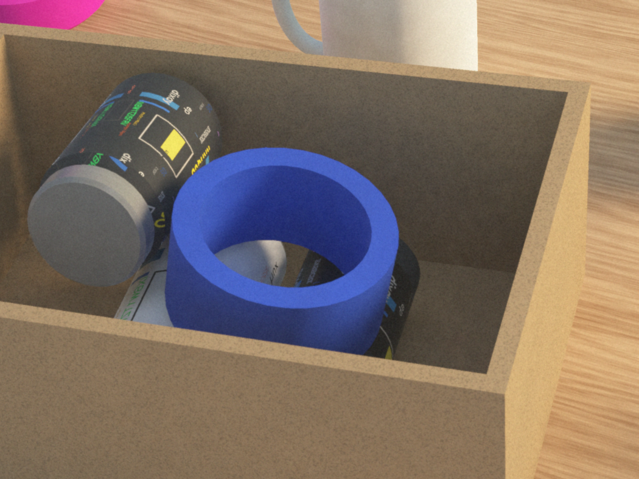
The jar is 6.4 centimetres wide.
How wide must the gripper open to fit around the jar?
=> 6.4 centimetres
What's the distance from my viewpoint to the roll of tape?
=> 94.5 centimetres
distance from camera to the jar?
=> 90.7 centimetres
